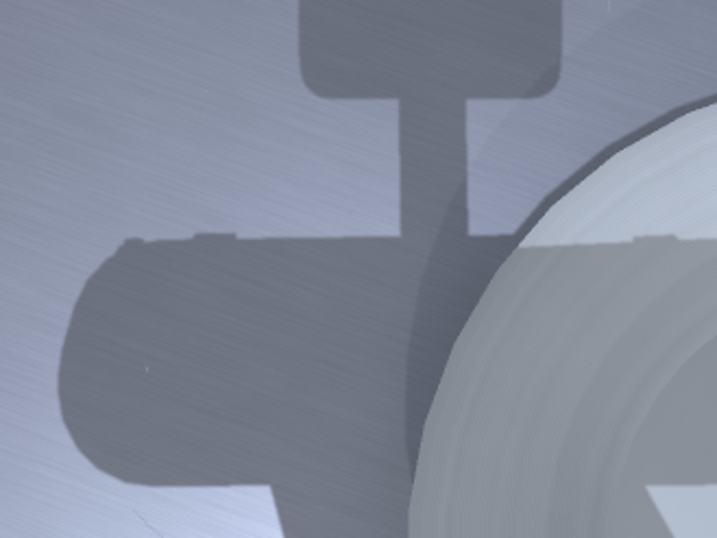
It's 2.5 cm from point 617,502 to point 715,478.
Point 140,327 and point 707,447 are 14.6 cm apart.
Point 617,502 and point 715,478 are 2.5 cm apart.
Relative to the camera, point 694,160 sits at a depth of 29.6 cm.
